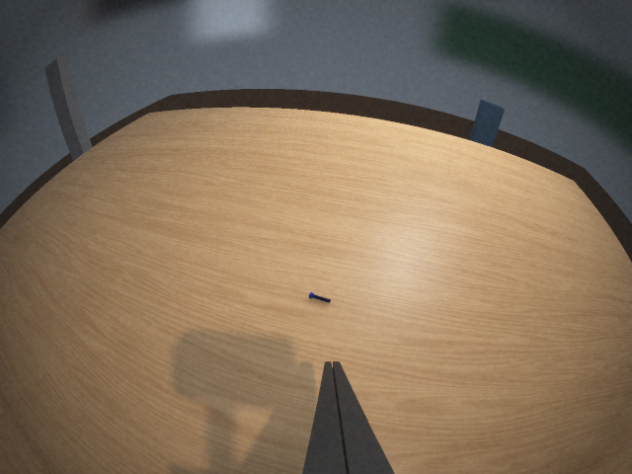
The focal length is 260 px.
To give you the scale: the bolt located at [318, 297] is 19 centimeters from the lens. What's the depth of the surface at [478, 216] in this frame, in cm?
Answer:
The distance between the lens and the surface at [478, 216] is 27.8 cm.
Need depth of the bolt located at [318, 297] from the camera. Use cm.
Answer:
The range from the camera to the bolt located at [318, 297] is 19 cm.
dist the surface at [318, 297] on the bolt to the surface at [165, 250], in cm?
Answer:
Measured in 3D, the distance from the surface at [318, 297] on the bolt to the surface at [165, 250] is 15.7 cm.
